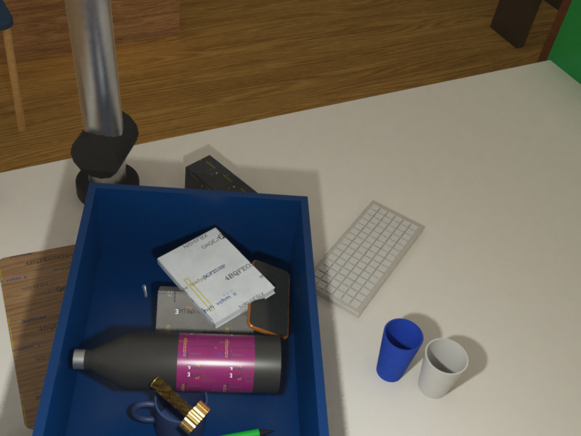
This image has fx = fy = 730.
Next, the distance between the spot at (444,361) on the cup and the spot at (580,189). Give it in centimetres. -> 71.7 cm
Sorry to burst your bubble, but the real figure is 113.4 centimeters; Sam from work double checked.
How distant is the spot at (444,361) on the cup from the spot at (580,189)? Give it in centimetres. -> 113.4 cm
